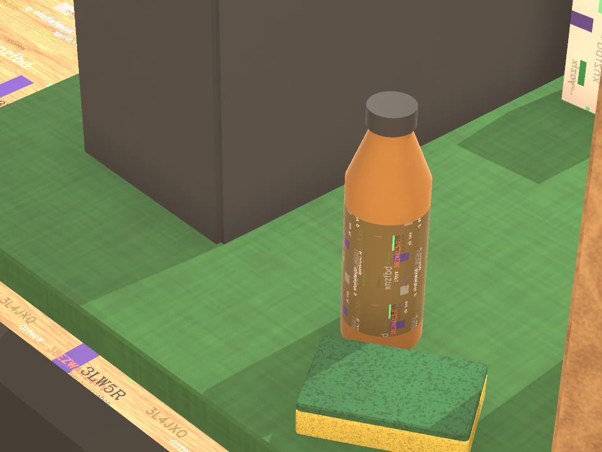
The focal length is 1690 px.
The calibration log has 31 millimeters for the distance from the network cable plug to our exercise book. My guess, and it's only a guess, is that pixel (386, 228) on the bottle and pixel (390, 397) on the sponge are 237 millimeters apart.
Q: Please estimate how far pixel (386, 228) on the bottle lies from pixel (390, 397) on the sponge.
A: Approx. 100 millimeters.
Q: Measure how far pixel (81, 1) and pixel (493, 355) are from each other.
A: Approx. 373 millimeters.
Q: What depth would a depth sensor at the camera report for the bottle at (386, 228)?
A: Approx. 997 millimeters.
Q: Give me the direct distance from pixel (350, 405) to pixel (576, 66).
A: Approx. 419 millimeters.
